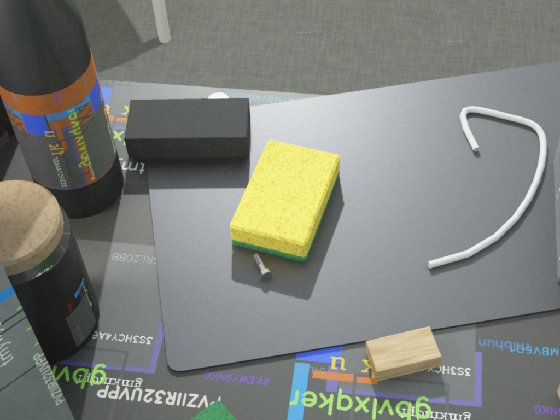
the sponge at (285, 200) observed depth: 79.2 centimetres
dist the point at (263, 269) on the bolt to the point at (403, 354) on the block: 13.5 centimetres
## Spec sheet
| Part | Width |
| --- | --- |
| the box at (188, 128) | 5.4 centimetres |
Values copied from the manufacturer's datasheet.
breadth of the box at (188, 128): 5.4 centimetres
